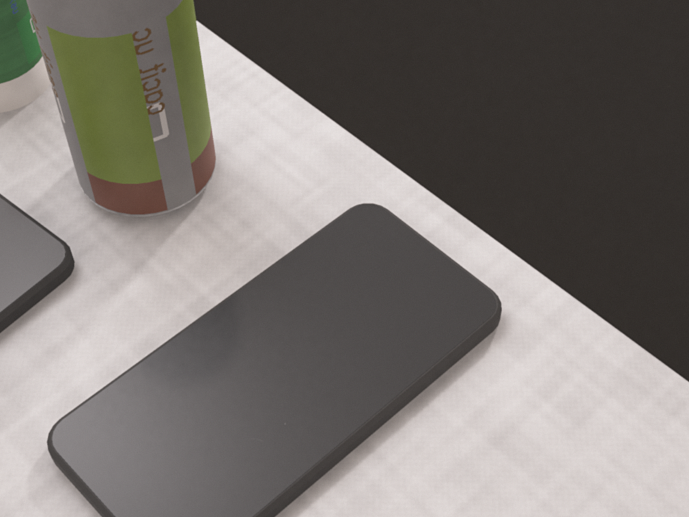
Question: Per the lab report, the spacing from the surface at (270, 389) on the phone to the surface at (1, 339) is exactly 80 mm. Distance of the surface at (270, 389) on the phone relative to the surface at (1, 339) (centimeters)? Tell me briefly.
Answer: It's 8 centimeters, as stated.

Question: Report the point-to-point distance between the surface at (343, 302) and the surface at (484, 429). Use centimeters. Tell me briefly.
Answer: Straight line: 5.3 centimeters.

